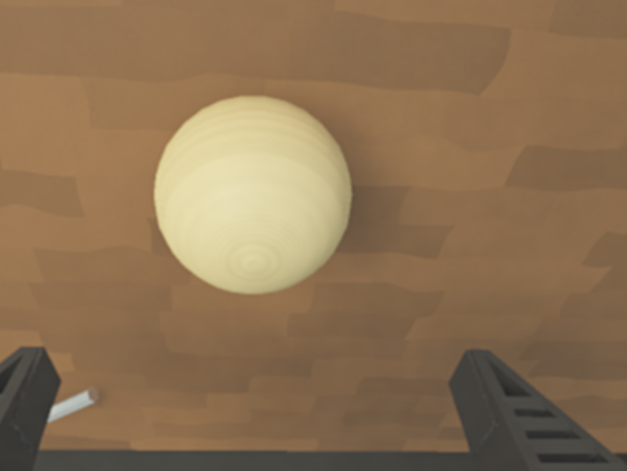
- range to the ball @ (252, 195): 8.2 centimetres
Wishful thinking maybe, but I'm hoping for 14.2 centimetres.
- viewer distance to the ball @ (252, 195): 8.2 centimetres
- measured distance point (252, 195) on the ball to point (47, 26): 6.1 centimetres
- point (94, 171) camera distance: 11.9 centimetres
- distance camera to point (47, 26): 9.5 centimetres
